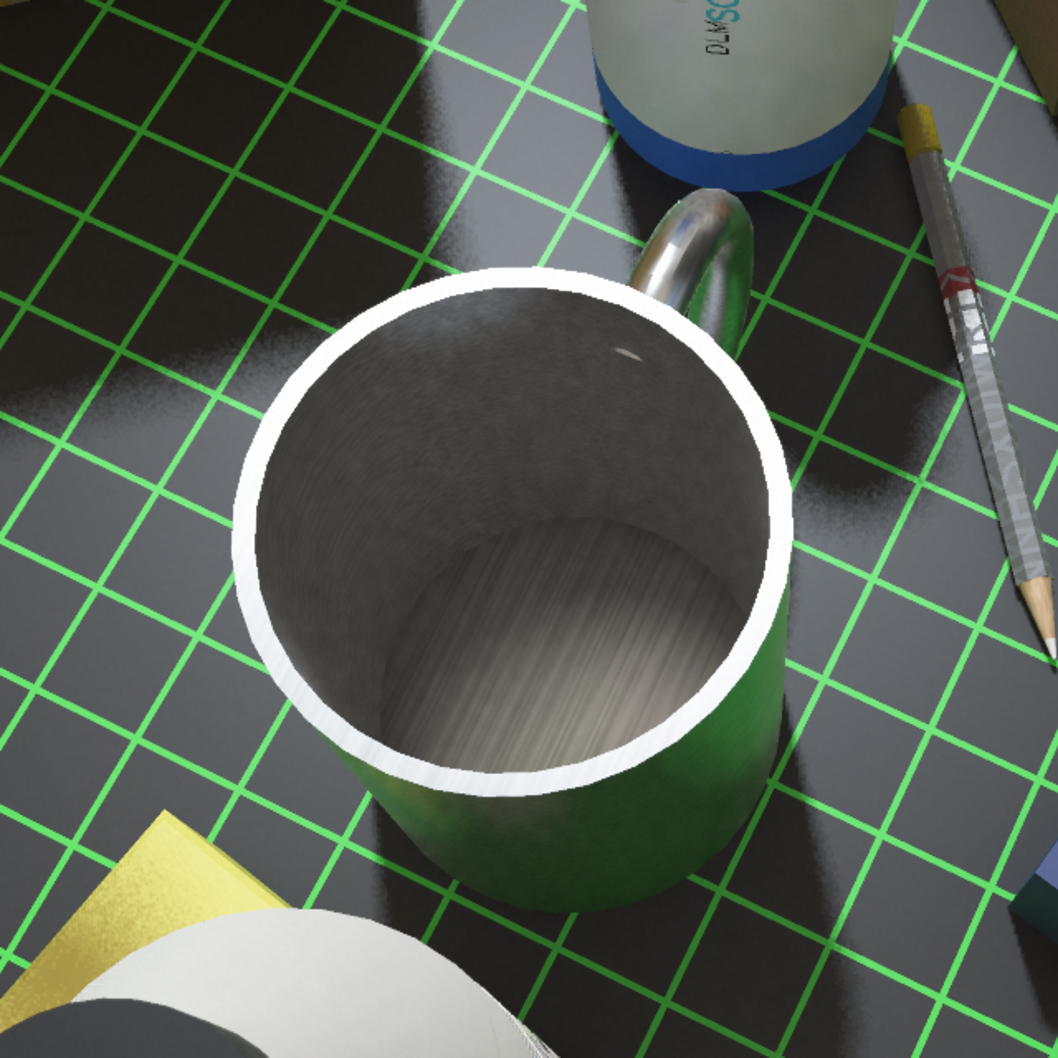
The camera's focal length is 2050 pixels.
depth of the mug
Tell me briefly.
About 37.5cm.
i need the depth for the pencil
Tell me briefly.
Its depth is about 38.6cm.
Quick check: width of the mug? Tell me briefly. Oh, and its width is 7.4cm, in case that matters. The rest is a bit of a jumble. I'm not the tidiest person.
7.4cm
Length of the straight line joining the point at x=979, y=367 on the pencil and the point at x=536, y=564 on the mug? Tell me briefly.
9.1cm
